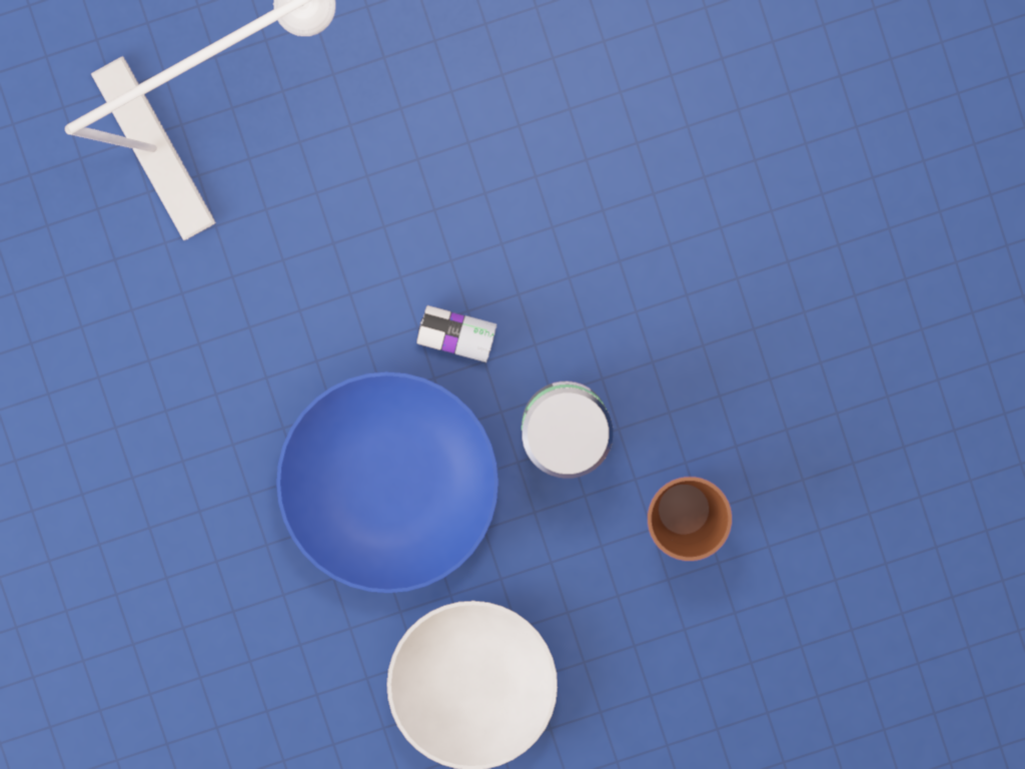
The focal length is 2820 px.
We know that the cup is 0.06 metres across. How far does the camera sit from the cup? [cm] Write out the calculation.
Actual size = 6.0 cm (from the question)
Edge pixels: (648, 518), (731, 518)
Apparent size = 731 - 648 = 83 px
Depth = focal length * actual size / apparent size = 2820 * 6.0 / 83 = 203.9 cm
